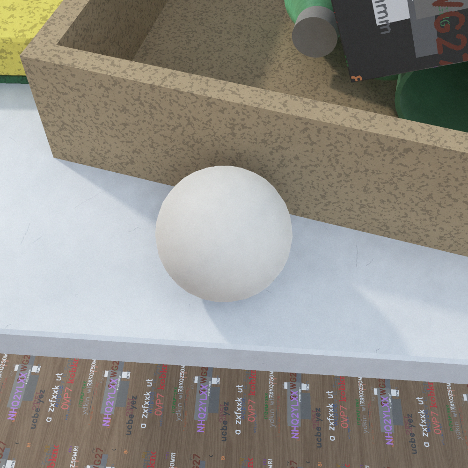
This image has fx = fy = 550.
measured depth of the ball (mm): 238
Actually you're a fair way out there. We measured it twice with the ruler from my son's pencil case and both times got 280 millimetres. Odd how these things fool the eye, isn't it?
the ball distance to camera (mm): 280
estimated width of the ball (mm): 74
